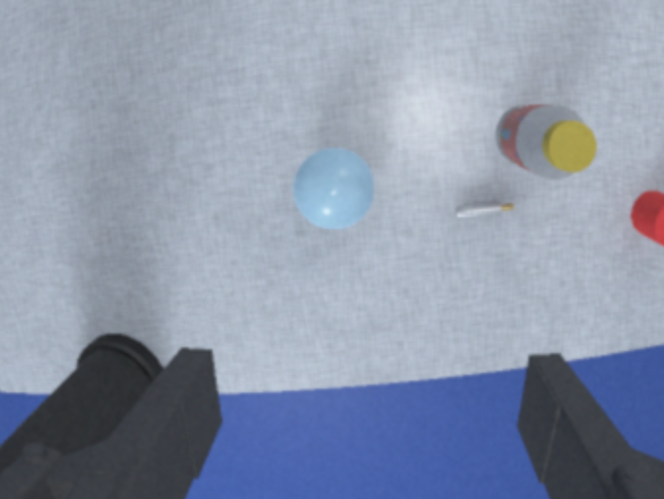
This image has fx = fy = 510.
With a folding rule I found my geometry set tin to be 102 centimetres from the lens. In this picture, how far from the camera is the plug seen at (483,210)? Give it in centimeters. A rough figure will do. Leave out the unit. 36
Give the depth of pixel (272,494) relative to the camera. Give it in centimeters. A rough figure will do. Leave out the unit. 131
